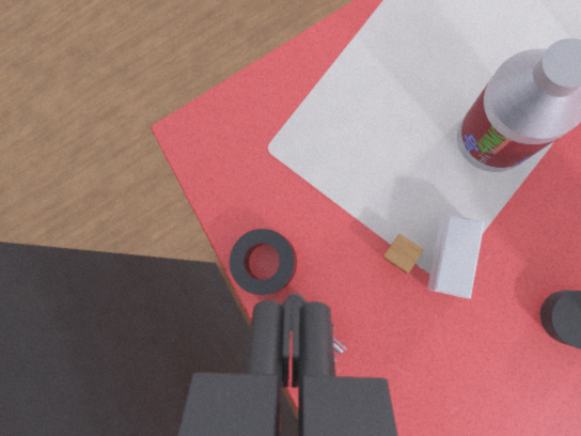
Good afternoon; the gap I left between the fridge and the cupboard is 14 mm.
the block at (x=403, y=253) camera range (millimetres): 336
